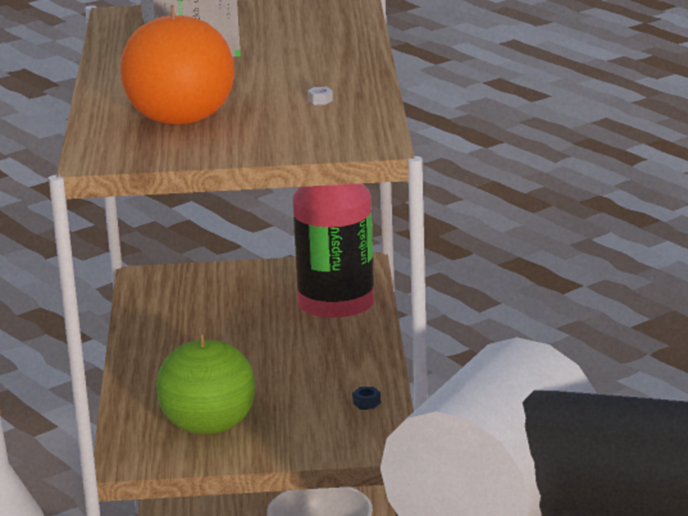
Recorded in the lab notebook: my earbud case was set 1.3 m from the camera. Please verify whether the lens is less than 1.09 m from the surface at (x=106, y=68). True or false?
False
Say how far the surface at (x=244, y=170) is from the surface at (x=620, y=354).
0.92 m
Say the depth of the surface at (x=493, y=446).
1.26 m
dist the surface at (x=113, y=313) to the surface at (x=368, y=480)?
0.36 m
